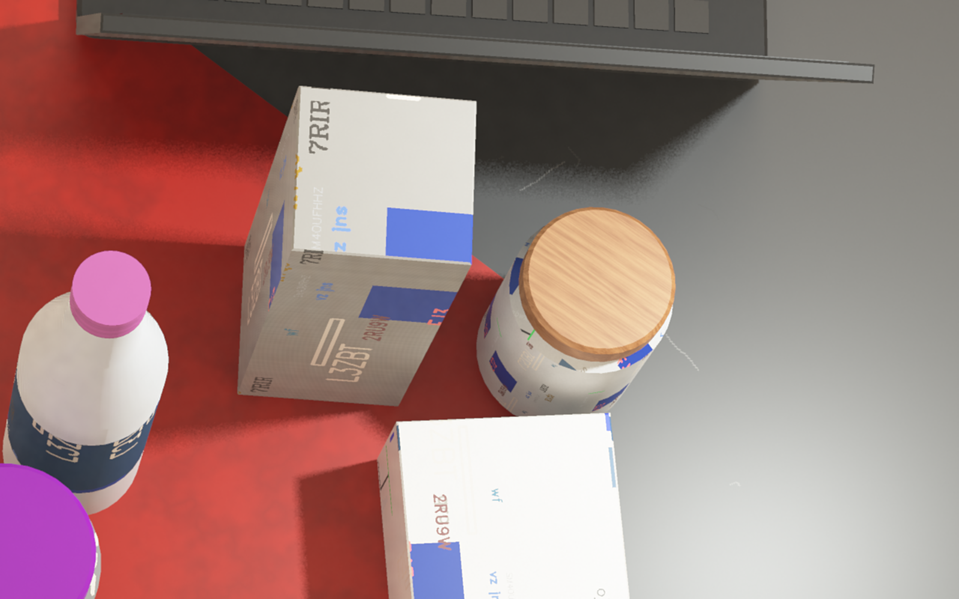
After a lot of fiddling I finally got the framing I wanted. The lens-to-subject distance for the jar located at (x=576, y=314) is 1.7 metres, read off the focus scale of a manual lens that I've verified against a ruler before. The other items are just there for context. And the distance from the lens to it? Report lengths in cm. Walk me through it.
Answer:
Depth ≈ 170.0 cm (as stated)
So the depth is 170.0 cm.
